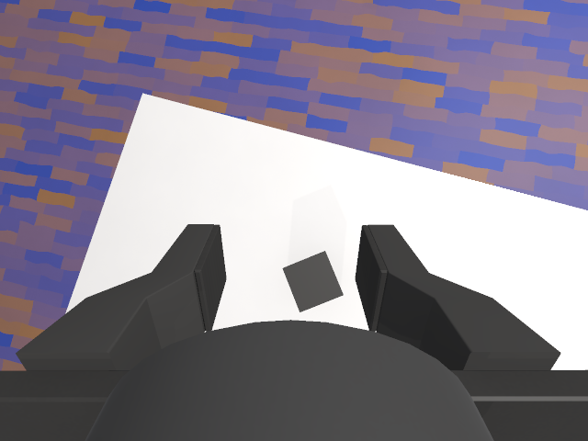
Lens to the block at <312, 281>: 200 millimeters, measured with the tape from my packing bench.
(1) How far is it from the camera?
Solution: 200 millimeters.
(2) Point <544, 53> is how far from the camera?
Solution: 232 millimeters.
